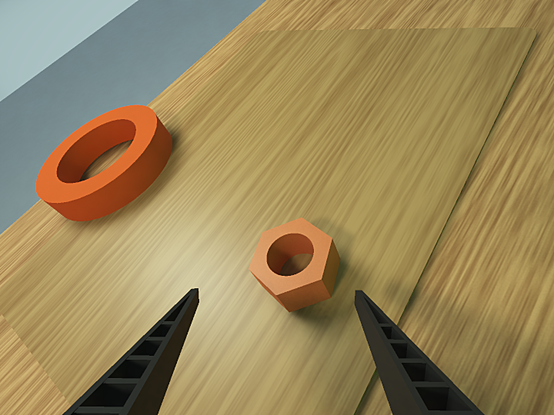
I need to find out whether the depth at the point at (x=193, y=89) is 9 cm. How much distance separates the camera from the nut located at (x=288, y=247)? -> 19.4 cm
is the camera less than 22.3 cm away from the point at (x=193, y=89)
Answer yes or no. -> no
